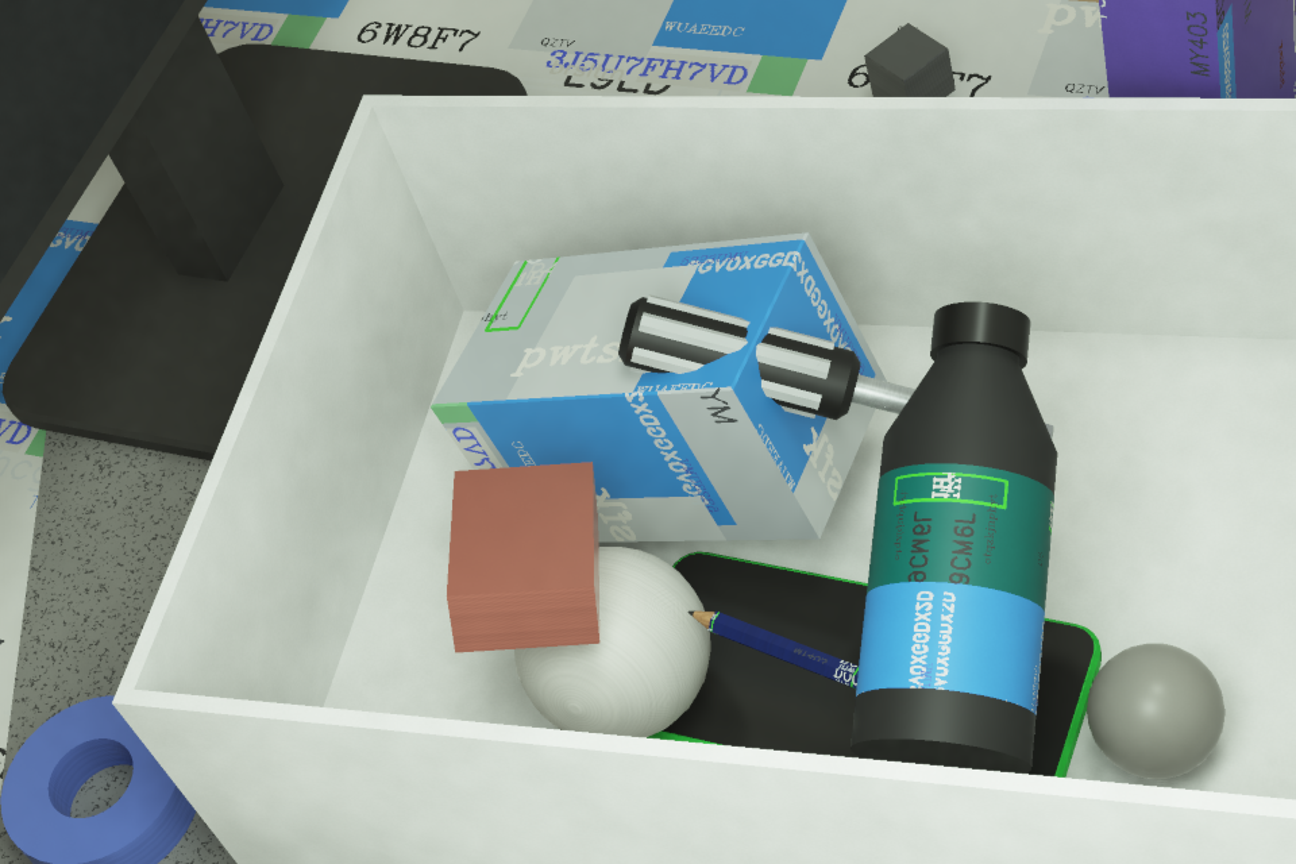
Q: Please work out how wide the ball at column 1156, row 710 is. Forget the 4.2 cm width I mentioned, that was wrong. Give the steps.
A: Depth ~ 73.7 cm
Edge pixels: (1107, 662), (1204, 759)
Size in pixels = sqrt((1204 - 1107)**2 + (759 - 662)**2) = 137 px
Focal length ~ 2350 px
Actual size = depth * size in pixels / focal length = 73.7 * 137 / 2350 = 4.3 cm
